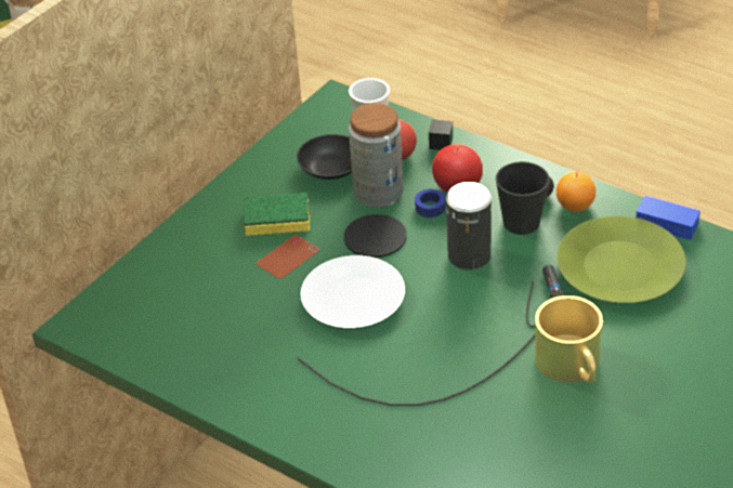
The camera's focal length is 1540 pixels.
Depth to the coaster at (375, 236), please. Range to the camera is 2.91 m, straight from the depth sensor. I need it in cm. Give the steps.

Depth ≈ 291.0 cm (as stated)
No estimate is needed, so the answer is 291.0 cm.
